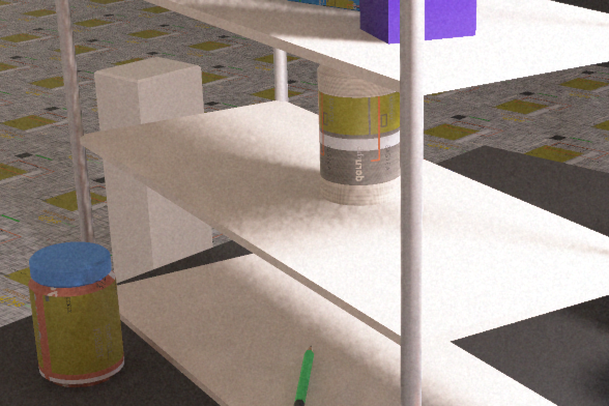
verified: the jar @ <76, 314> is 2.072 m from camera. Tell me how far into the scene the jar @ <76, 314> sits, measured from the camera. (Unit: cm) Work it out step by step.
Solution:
Distance = 207.2 cm (given)
Answer: 207.2 cm
